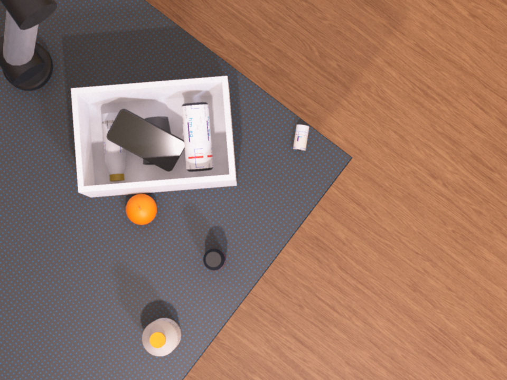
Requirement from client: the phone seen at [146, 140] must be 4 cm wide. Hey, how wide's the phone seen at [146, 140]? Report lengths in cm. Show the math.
Depth ≈ 233.2 cm
Edge pixels: (138, 155), (154, 124)
Span in pixels = √((154 - 138)² + (155 - 124)²) = 35 px
Focal length ≈ 1180 px
Real span = depth · span in pixels / focal length = 233.2 · 35 / 1180 = 6.9 cm
